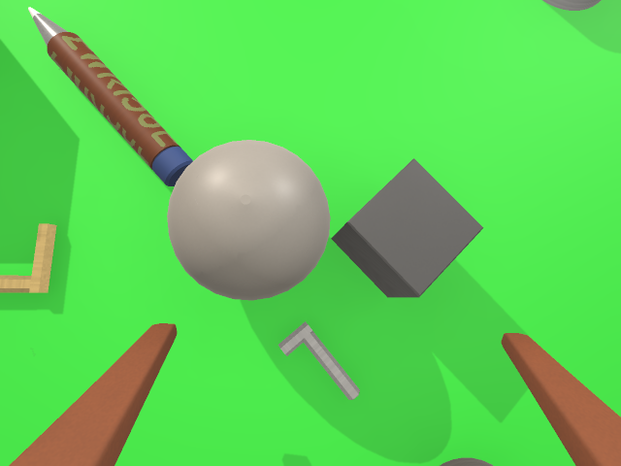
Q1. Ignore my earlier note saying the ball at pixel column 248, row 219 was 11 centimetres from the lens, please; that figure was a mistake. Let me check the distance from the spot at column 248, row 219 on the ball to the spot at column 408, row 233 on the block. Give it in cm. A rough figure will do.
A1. Looks like 6 centimetres.

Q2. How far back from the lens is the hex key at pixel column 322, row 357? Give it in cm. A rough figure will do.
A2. 14 centimetres or so.

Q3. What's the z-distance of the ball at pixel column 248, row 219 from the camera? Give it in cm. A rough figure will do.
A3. The depth is 10 centimetres.

